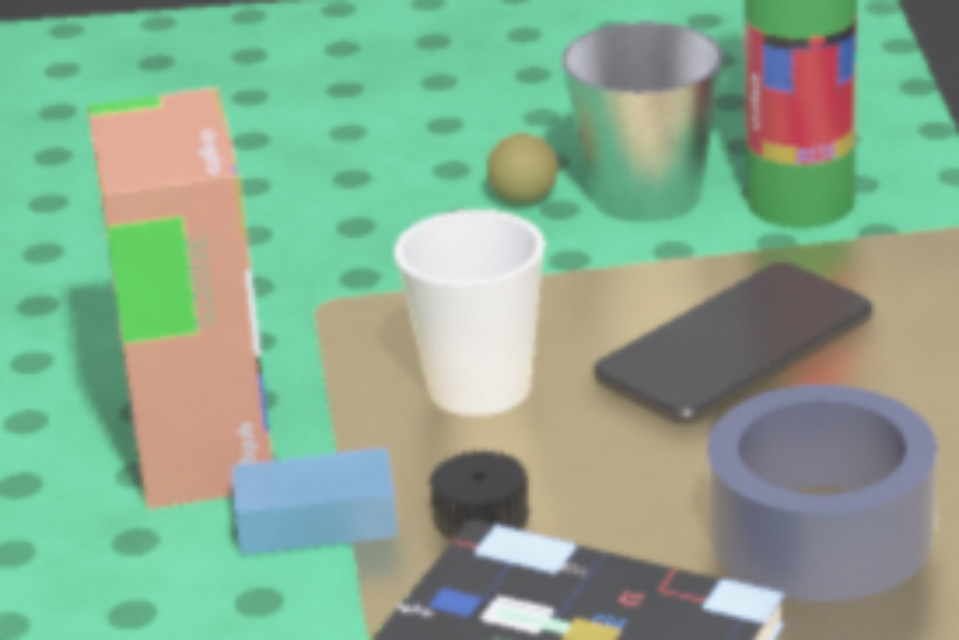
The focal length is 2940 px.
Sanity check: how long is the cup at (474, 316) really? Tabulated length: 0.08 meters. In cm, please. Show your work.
Actual span = 8.0 cm (your figure)
No estimate is needed, so the answer is 8.0 cm.
